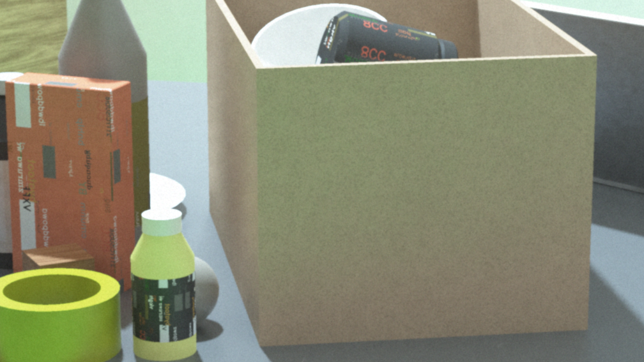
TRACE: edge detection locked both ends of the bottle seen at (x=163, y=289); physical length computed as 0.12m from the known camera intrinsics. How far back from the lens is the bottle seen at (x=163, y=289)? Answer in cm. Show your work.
True span = 12.0 cm (as stated)
Endpoints: (161, 208), (164, 360)
Span in pixels = sqrt((164 - 161)**2 + (360 - 208)**2) = 152 px
Focal length ~ 2050 px
Distance = focal length * true span / span in pixels = 2050 * 12.0 / 152 = 161.8 cm
